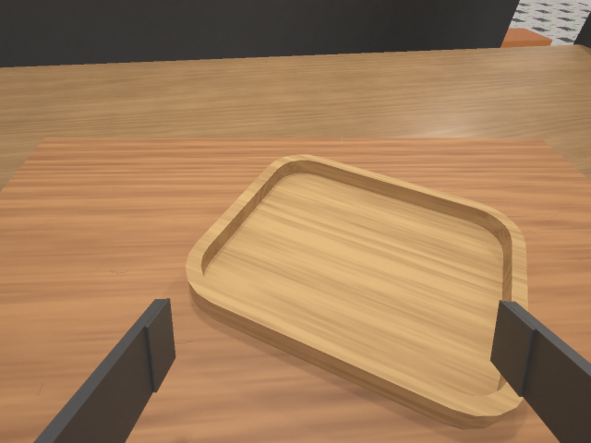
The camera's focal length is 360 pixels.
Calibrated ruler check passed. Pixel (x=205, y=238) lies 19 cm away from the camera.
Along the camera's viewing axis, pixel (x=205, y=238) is 19 cm out.
